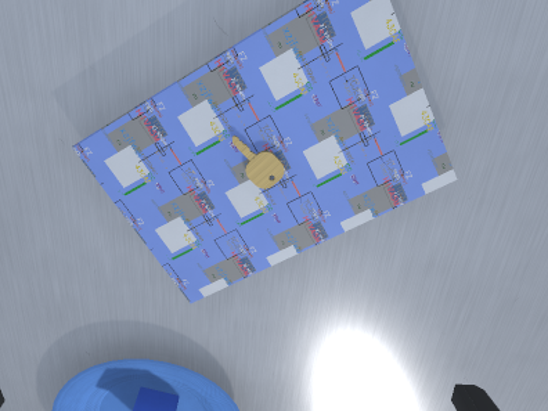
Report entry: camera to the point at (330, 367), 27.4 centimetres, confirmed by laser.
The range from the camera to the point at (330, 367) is 27.4 centimetres.
